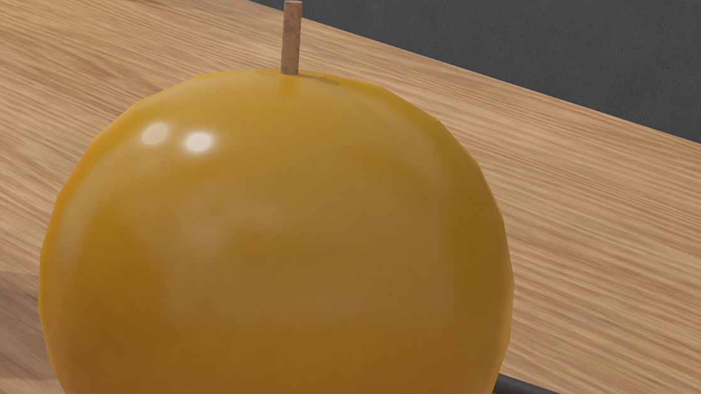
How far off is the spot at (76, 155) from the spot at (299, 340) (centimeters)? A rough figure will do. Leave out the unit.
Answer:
29
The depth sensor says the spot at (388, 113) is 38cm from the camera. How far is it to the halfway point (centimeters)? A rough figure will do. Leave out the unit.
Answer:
19
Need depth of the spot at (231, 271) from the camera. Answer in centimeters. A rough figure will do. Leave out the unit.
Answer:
36
